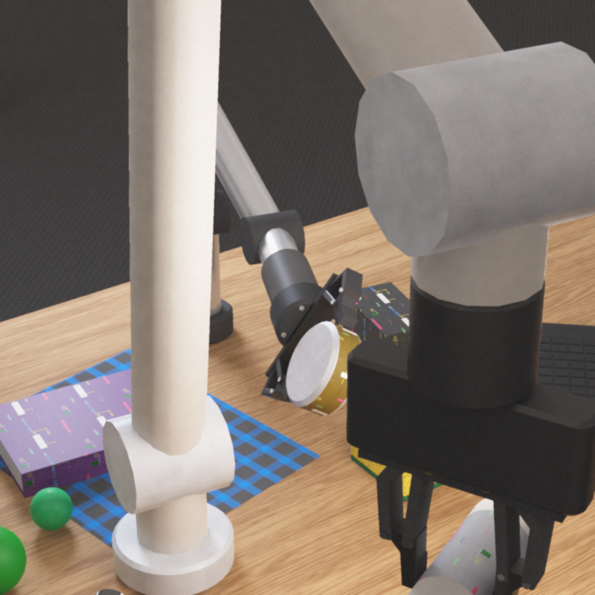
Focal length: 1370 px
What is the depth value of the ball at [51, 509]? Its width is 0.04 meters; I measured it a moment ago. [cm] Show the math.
Real size ≈ 4.0 cm (your figure)
Edges: (30, 508), (72, 508)
Size in the image = 72 − 30 = 42 px
Distance from the camera = focal length × real size ÷ size in the image = 1370 × 4.0 ÷ 42 = 130.5 cm
